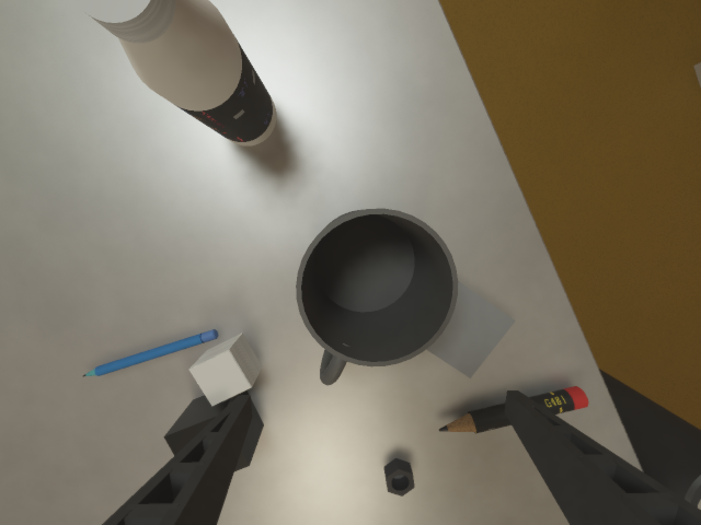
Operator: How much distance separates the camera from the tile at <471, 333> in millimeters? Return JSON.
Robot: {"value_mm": 283}
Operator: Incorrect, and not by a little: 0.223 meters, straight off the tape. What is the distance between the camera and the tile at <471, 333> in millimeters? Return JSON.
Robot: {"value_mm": 223}
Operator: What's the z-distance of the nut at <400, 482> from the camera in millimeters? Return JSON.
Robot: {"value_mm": 240}
